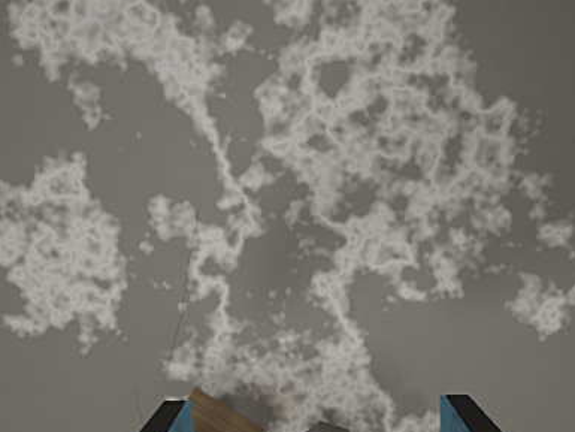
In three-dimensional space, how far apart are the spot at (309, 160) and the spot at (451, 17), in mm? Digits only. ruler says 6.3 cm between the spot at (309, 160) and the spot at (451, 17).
63
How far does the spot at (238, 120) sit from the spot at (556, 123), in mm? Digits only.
103
